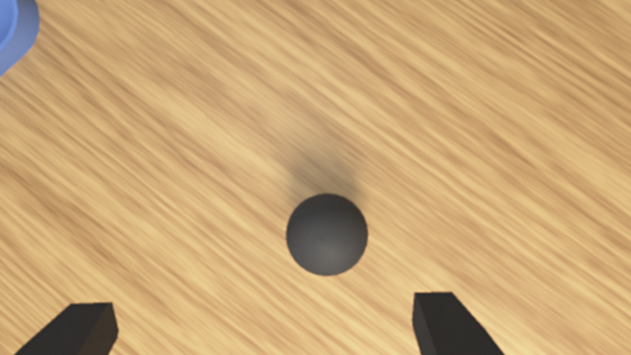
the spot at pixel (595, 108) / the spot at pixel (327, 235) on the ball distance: 0.14 meters
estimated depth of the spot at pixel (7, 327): 0.288 meters
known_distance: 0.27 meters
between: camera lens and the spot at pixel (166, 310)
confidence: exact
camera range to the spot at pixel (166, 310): 0.27 meters
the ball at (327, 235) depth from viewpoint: 0.207 meters
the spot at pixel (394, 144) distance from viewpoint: 0.239 meters
